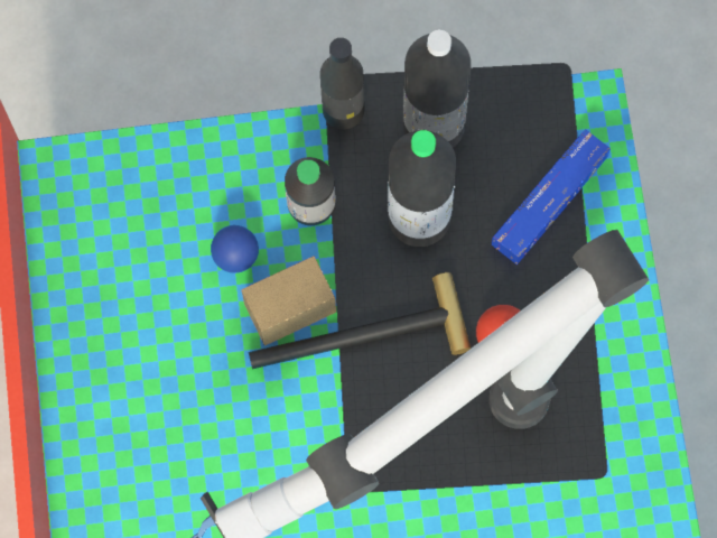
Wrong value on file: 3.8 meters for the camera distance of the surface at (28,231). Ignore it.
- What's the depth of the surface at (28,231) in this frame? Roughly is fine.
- about 3.1 meters
